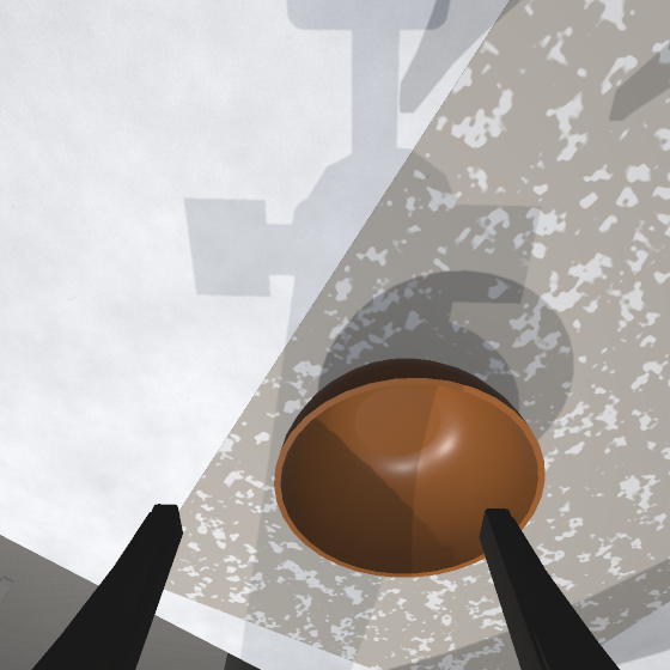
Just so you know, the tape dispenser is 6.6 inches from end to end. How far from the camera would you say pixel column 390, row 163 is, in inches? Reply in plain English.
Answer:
Along the camera's viewing axis, pixel column 390, row 163 is 8 inches out.
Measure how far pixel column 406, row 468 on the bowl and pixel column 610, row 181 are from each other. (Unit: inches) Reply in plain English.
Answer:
The straight-line distance between pixel column 406, row 468 on the bowl and pixel column 610, row 181 is 7 inches.
